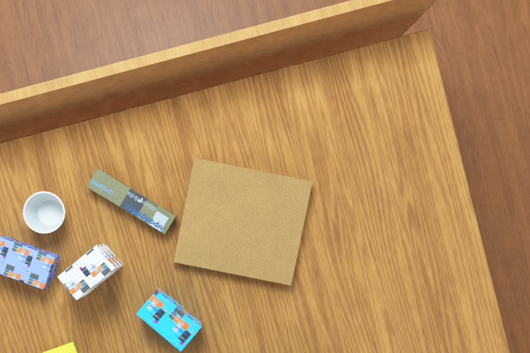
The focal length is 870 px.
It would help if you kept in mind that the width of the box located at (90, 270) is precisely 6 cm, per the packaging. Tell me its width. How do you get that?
Actual span ≈ 6.0 cm (your figure)
Answer: 6.0 cm
